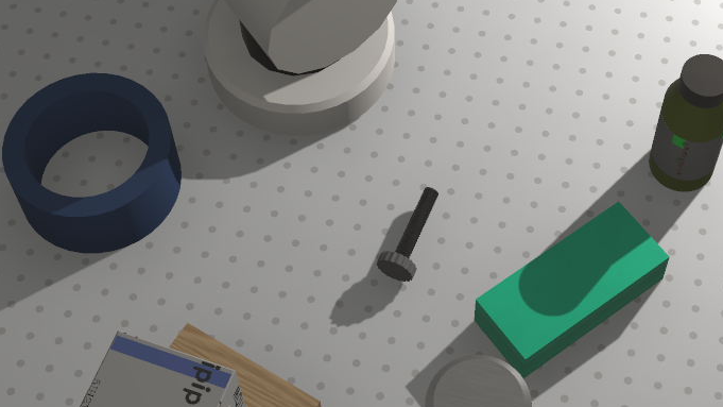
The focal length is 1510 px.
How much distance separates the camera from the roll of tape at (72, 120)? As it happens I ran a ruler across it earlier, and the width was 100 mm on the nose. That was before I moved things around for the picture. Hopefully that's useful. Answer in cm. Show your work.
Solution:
Real size = 10.0 cm, as given
Edge pixels: (17, 198), (170, 127)
Size in pixels = √((170 − 17)² + (198 − 127)²) = 169 px
Depth = focal length × real size ÷ size in pixels = 1510 × 10.0 ÷ 169 = 89.3 cm
